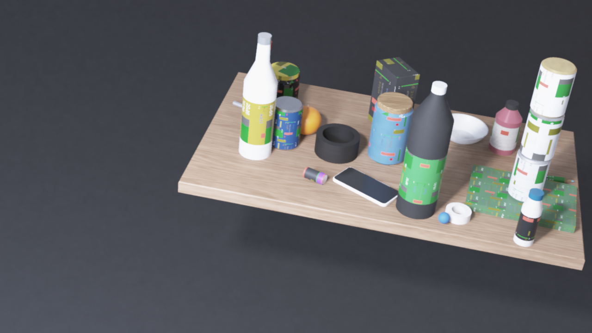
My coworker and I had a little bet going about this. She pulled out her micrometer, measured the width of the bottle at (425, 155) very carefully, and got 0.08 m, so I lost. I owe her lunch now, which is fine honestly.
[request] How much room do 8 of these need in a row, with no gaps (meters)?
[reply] 0.64 m
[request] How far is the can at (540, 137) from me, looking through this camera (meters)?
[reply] 1.95 m
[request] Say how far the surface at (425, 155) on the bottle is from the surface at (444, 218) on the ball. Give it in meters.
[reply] 0.15 m
